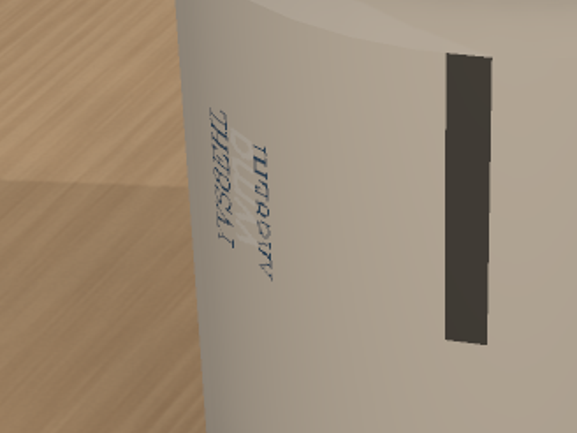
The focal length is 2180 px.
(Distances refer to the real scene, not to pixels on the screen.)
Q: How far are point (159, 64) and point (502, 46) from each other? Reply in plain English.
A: 21.4 centimeters or so.
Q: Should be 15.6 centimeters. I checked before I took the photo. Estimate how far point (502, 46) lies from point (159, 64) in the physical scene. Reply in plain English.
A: It comes to 15.6 centimeters.
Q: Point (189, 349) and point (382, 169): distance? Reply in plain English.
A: Straight line: 8.9 centimeters.
